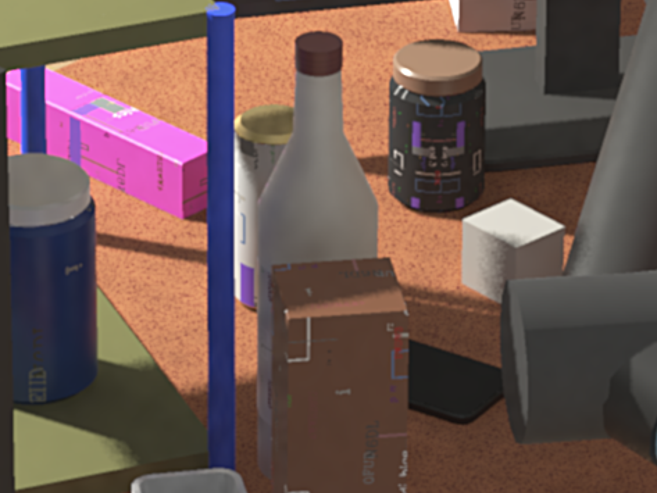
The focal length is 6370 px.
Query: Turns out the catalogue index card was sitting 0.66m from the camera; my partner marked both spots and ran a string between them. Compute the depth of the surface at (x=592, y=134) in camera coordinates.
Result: Approx. 4.47m
